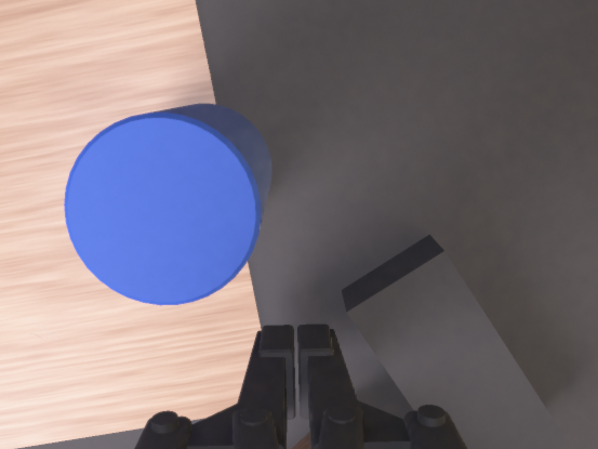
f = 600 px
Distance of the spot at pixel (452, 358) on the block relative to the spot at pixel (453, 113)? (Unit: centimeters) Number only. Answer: 5.9
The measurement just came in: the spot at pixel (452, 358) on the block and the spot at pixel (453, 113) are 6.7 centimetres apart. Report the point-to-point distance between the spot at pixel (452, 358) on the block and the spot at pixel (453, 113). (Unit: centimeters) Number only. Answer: 6.7
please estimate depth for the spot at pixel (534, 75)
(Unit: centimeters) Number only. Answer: 16.5
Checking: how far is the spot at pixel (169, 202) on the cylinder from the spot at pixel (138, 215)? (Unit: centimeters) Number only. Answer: 0.6
